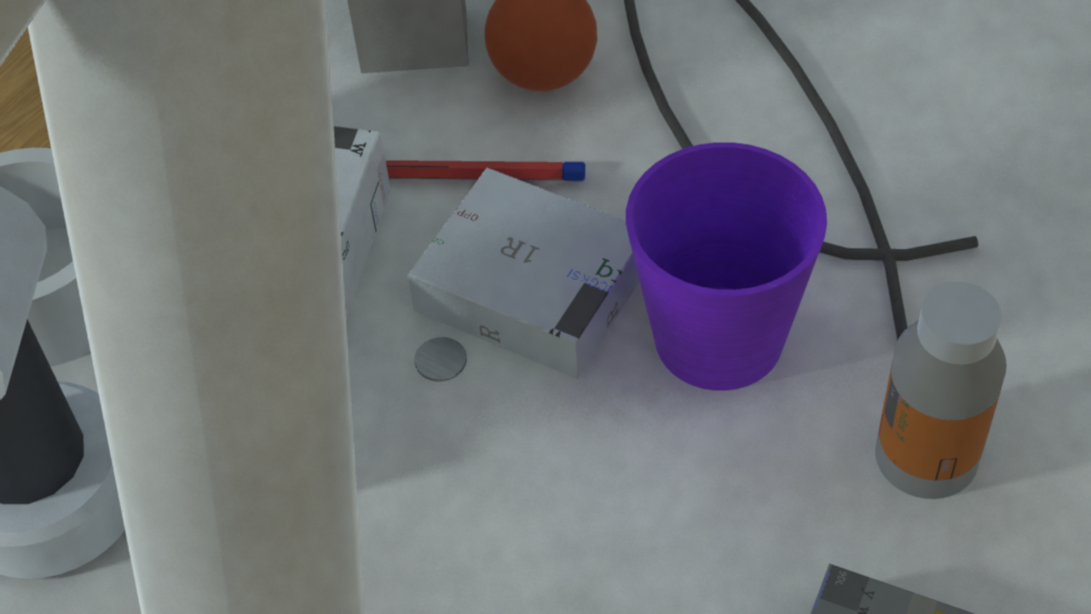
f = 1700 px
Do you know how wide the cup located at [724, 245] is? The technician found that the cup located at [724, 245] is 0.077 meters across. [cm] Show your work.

True size = 7.7 cm (given)
No estimate is needed, so the answer is 7.7 cm.
